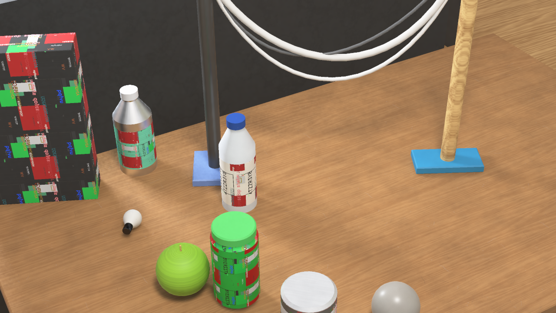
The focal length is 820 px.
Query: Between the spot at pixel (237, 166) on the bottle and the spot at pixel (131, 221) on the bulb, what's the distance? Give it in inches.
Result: 7.6 inches.
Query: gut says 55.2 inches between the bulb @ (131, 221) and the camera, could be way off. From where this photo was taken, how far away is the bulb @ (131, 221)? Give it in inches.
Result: 51.6 inches.
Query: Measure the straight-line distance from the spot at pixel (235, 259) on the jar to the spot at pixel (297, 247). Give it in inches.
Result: 7.5 inches.
